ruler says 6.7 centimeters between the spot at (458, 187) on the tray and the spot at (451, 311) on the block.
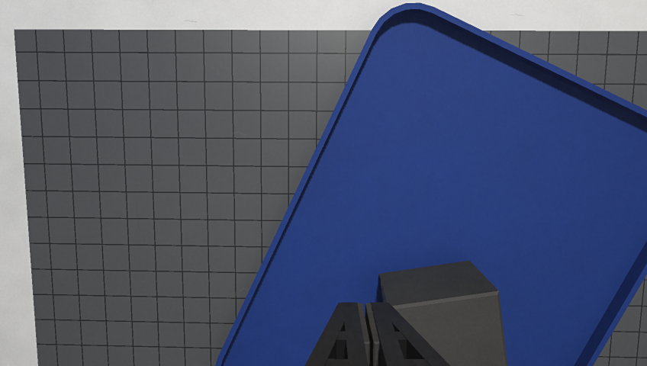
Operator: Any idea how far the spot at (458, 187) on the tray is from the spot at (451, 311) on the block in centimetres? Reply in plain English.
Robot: It comes to 6.7 centimeters.
